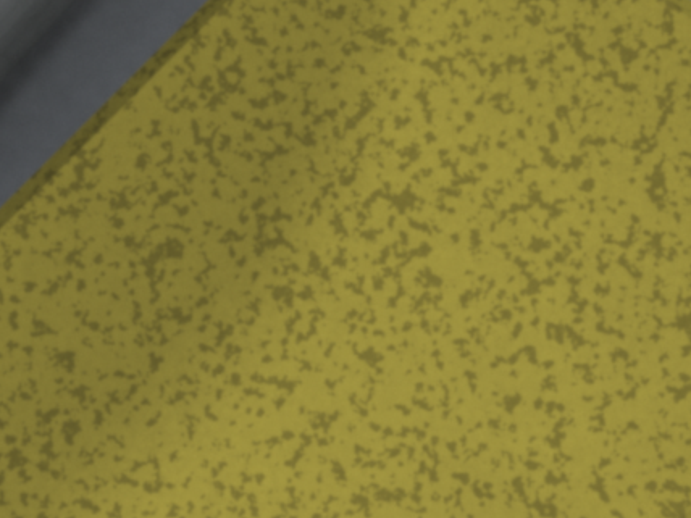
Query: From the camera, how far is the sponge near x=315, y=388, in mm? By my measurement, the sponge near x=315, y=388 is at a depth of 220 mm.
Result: 220 mm, going by the figure you gave.
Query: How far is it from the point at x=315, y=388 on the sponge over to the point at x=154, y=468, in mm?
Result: I get 14 mm.
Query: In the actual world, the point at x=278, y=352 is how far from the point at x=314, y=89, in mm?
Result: It comes to 21 mm.
